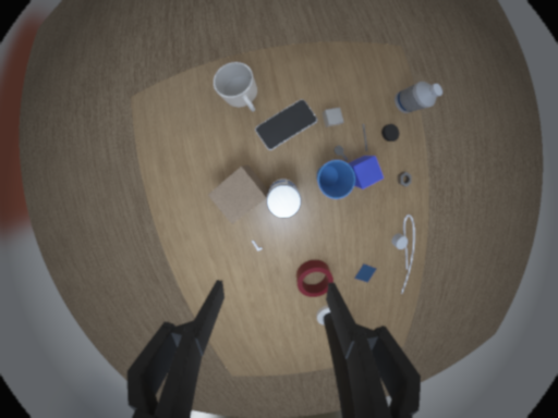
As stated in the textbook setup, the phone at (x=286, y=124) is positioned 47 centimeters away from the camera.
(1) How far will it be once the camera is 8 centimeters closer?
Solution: 39 centimeters
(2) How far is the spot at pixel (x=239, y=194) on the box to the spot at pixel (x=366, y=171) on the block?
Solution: 29.4 centimeters
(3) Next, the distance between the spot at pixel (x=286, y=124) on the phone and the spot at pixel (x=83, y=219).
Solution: 235.6 centimeters
